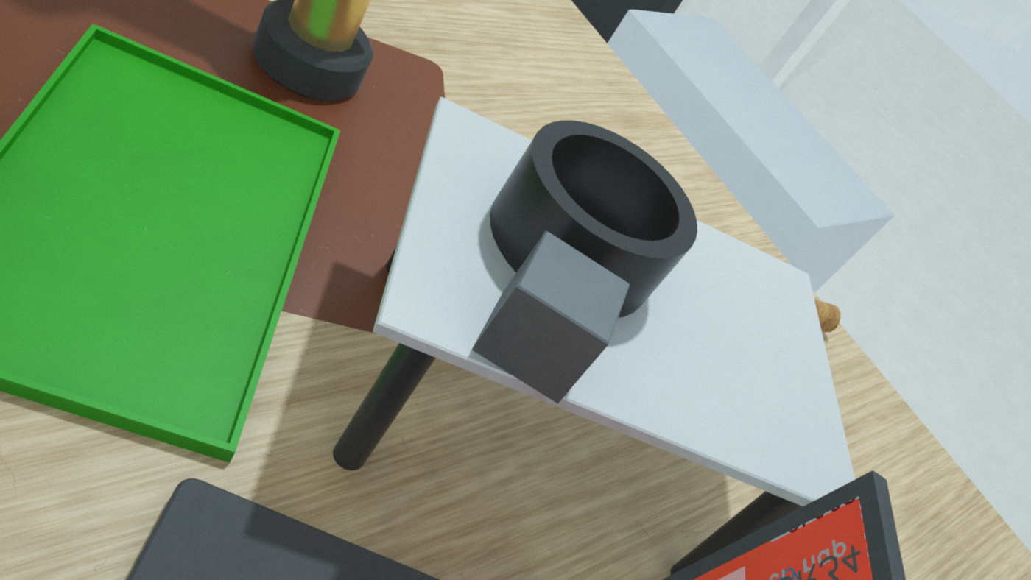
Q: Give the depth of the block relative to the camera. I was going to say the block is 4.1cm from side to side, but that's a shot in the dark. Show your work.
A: Physical size: about 4.9 cm
Edge pixels: (506, 288), (602, 350)
Size in the image = sqrt((602 - 506)^2 + (350 - 288)^2) = 114 px
Focal length: about 930 px
Depth = focal length * physical size / size in the image = 930 * 4.9 / 114 = 40.0 cm
